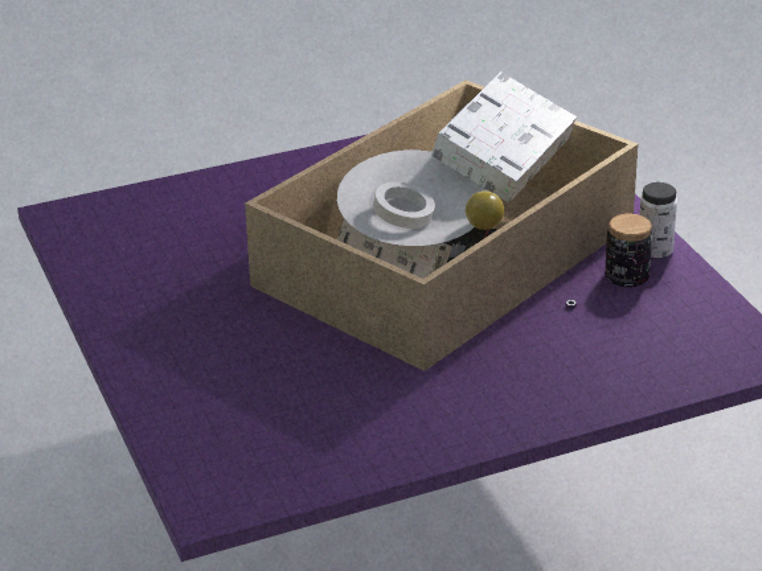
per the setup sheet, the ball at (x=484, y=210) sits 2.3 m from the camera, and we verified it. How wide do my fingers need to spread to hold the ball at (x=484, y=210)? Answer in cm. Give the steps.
Depth = 230.0 cm (your figure)
Edge pixels: (466, 210), (503, 210)
Apparent size = 503 - 466 = 37 px
Focal length ≈ 1840 px
Physical size = depth · apparent size / focal length = 230.0 · 37 / 1840 = 4.6 cm
